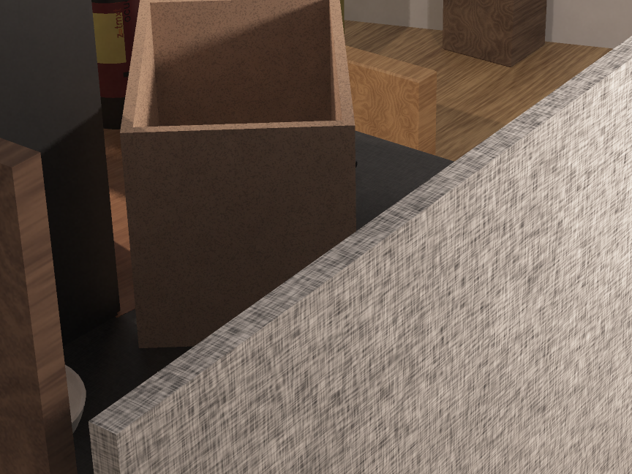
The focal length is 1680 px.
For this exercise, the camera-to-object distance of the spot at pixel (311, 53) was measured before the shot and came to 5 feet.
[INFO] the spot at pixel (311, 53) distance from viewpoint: 5 feet
